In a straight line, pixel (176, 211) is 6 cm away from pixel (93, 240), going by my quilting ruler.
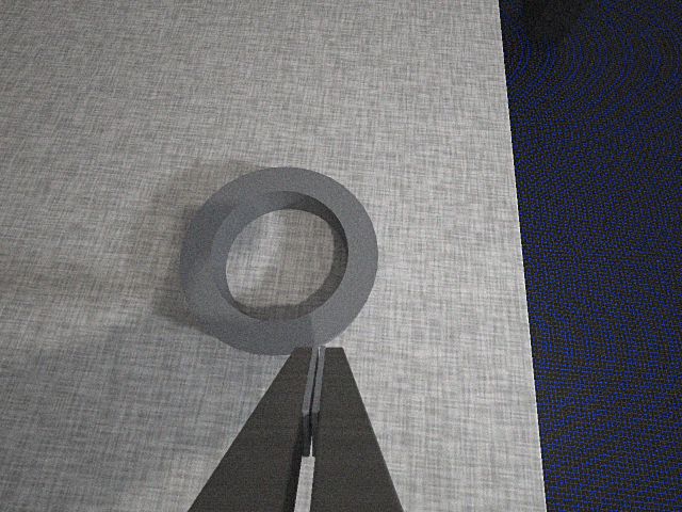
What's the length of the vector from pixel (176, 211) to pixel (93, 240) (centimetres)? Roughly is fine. 6 cm
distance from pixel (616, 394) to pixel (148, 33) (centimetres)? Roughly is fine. 124 cm
